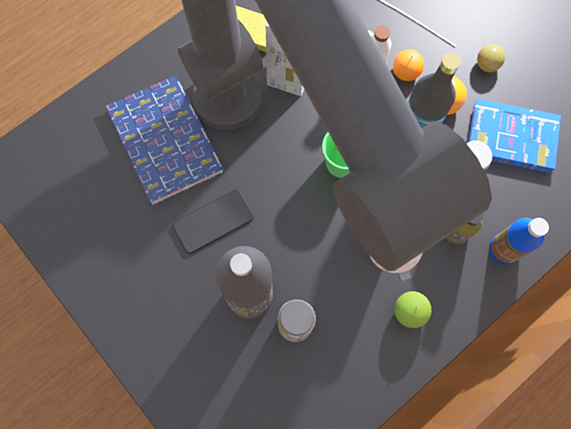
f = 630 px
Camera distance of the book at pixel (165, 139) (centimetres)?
It's 128.5 centimeters away.
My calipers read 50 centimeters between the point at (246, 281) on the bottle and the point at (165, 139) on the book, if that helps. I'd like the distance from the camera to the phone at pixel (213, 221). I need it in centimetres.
It's 136.2 centimeters away.
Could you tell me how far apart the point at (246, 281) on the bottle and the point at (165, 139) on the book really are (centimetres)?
The answer is 50 centimeters.
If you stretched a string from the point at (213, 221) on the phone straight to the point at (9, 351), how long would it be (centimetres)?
Straight line: 108.1 centimeters.
